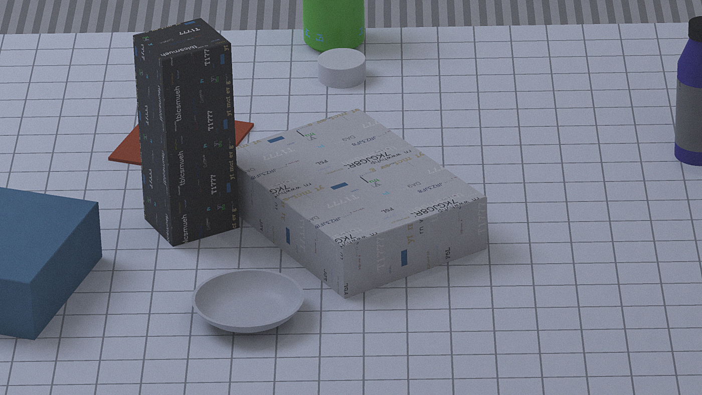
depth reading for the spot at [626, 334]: 2.57 m
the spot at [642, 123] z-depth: 2.91 m
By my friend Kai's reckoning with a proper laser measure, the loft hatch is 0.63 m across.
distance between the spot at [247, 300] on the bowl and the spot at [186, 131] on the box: 0.17 m
